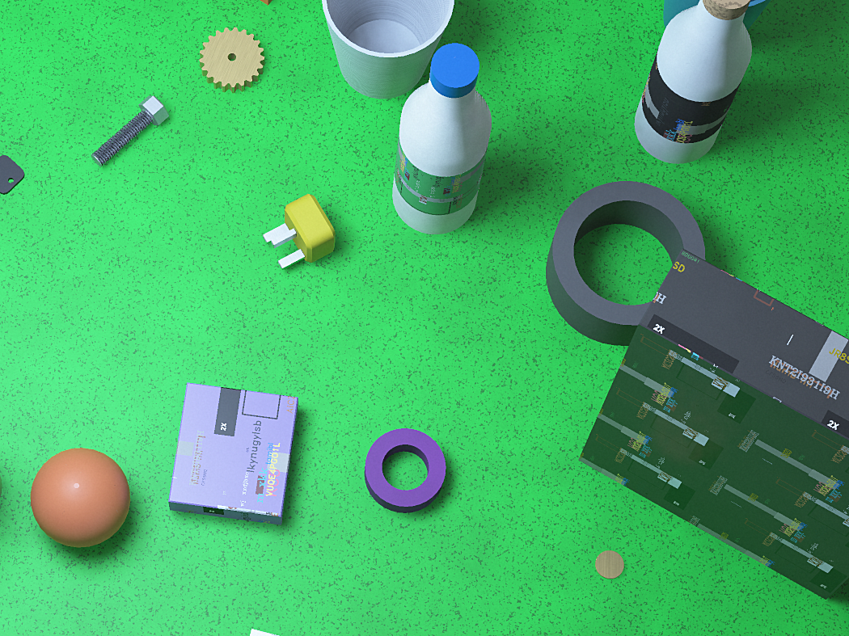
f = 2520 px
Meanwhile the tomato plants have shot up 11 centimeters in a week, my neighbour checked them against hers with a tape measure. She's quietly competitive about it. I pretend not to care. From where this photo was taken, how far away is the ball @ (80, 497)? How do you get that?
Actual size ≈ 6.6 cm
Opposite edges: (33, 513), (127, 481)
Size in the image = √((127 - 33)² + (513 - 481)²) = 99 px
Depth = focal length × actual size / size in the image = 2520 × 6.6 / 99 = 168.0 cm
